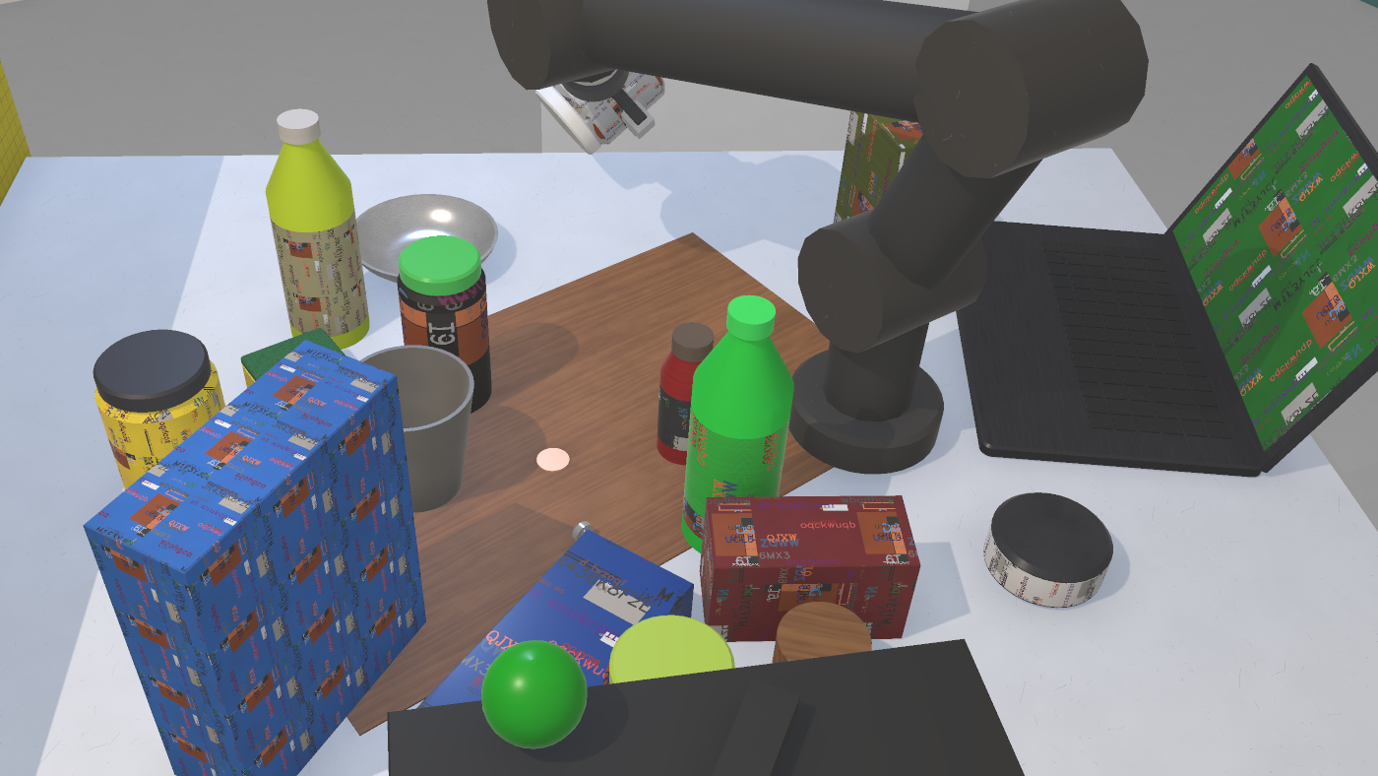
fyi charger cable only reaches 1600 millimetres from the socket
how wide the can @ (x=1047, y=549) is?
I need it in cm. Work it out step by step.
Depth ≈ 88.8 cm
Endpoints: (988, 530), (1107, 569)
Apparent span = √((1107 - 988)² + (569 - 530)²) = 125 px
Focal length ≈ 1280 px
Actual span = depth × apparent span / focal length = 88.8 × 125 / 1280 = 8.7 cm
